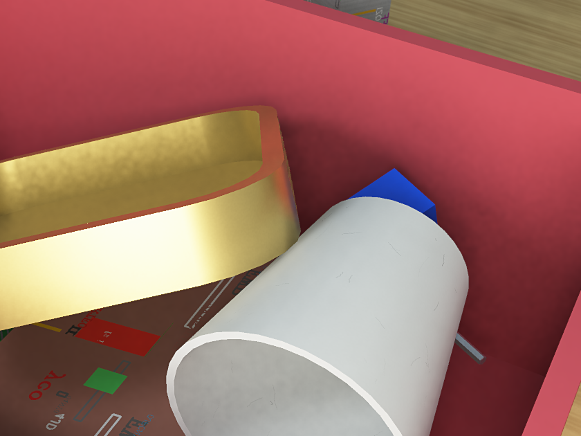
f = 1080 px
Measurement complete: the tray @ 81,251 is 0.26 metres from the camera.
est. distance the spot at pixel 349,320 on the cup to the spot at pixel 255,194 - 0.04 metres.
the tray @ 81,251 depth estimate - 0.26 metres.
